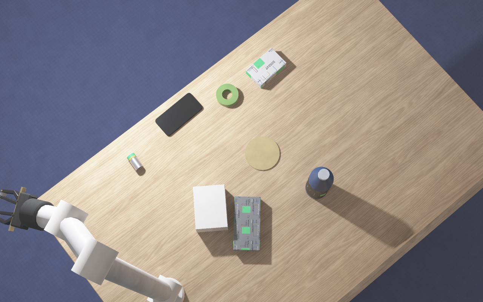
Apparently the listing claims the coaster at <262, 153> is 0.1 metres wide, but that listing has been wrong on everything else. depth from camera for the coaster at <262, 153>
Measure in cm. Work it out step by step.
Actual span ~ 10.4 cm
Opposite edges: (245, 153), (279, 153)
Apparent span = 279 - 245 = 34 px
Focal length ~ 690 px
Distance = focal length * actual span / apparent span = 690 * 10.4 / 34 = 211.1 cm
